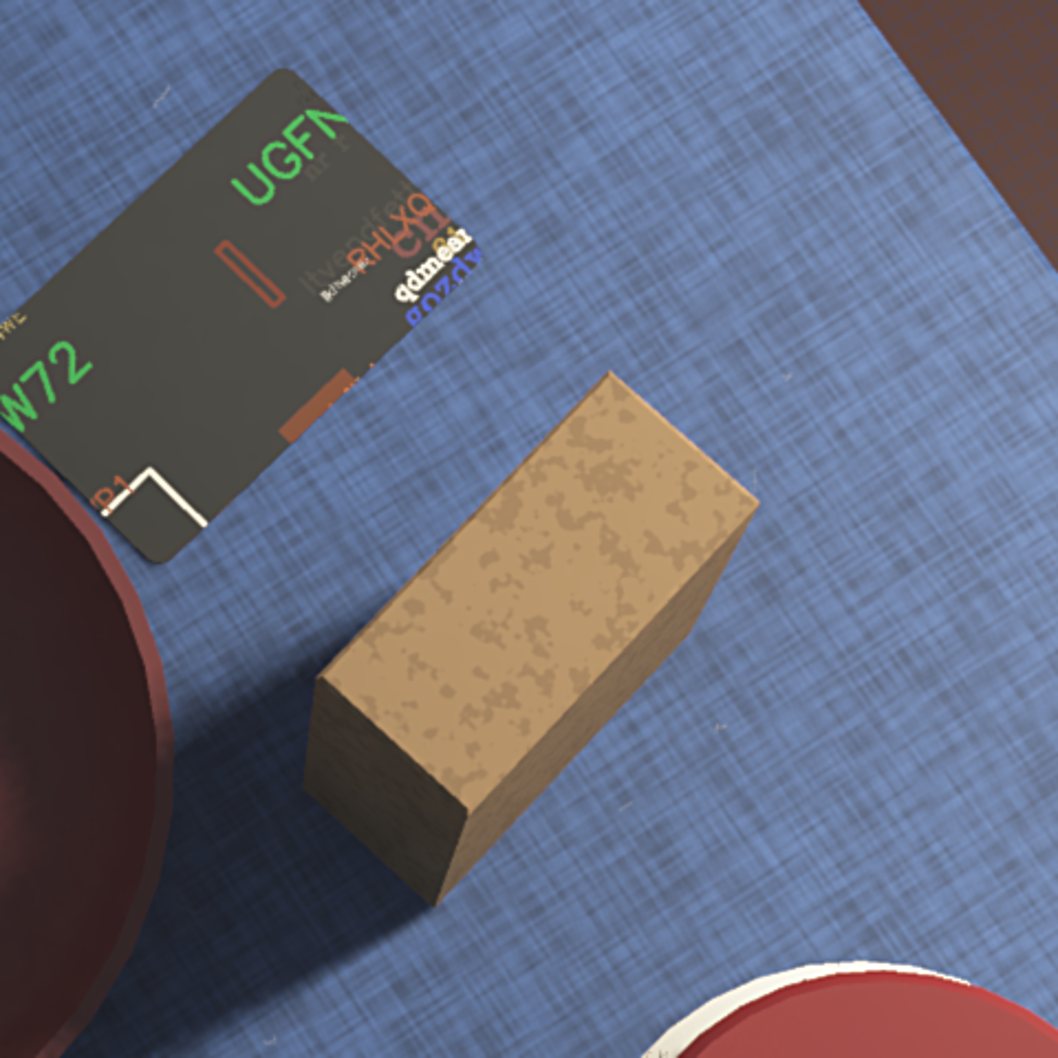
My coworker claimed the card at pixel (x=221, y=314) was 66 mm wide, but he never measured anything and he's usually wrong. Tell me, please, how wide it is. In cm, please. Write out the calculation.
Distance from the camera: about 71.4 cm
Opposite edges: (124, 211), (319, 415)
Apparent span = sqrt((319 - 124)^2 + (415 - 211)^2) = 282 px
Focal length: about 3850 px
True span = distance from the camera * apparent span / focal length = 71.4 * 282 / 3850 = 5.2 cm
